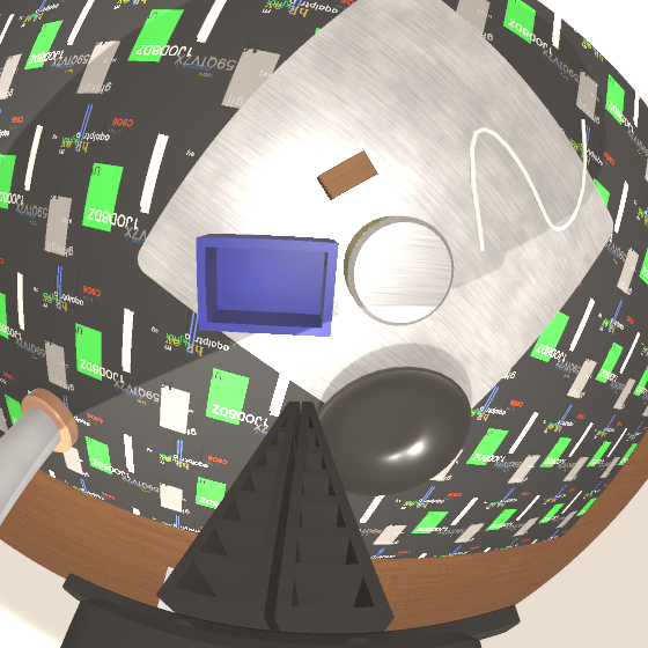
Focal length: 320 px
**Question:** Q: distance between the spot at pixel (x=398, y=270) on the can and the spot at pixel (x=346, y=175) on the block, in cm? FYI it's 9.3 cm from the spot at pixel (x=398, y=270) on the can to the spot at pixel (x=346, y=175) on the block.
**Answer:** 9.3 cm

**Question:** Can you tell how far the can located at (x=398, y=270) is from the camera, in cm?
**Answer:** 26.8 cm

